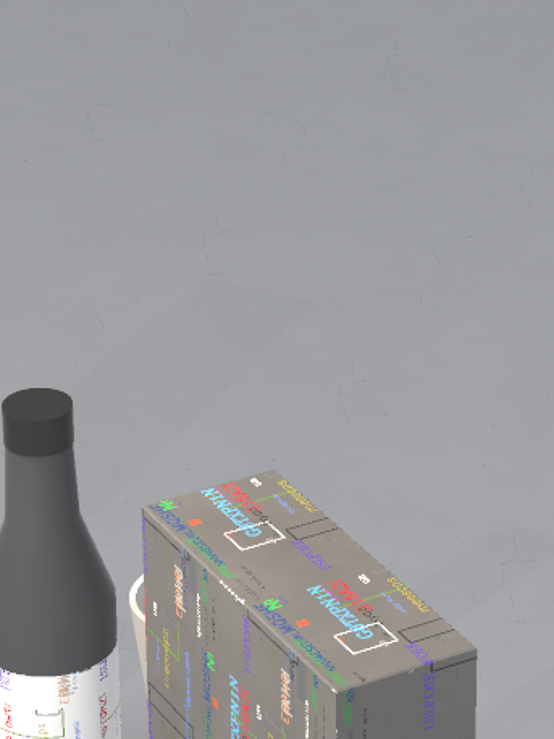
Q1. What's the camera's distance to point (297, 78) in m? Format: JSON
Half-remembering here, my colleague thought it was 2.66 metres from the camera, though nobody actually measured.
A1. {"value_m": 2.37}

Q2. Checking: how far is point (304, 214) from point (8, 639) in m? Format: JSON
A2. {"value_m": 0.73}

